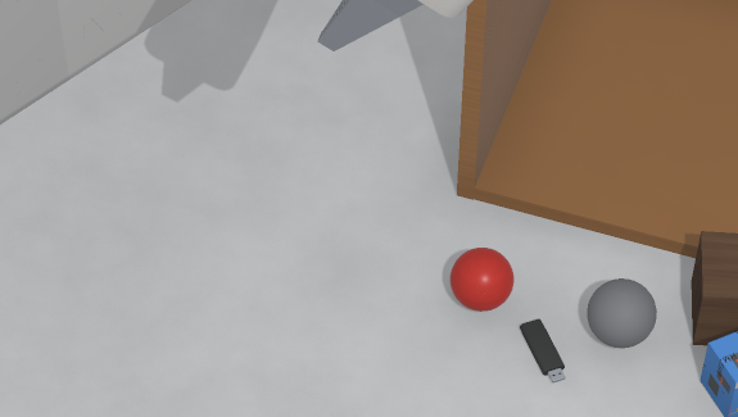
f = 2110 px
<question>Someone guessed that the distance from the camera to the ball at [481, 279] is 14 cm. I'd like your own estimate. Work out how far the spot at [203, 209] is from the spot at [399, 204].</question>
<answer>Somewhere around 11.7 cm.</answer>
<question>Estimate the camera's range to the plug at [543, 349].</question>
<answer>Somewhere near 119.2 cm.</answer>
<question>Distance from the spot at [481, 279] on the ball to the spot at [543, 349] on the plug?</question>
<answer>About 5.3 cm, straight-line.</answer>
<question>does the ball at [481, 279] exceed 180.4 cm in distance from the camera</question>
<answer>Nope.</answer>
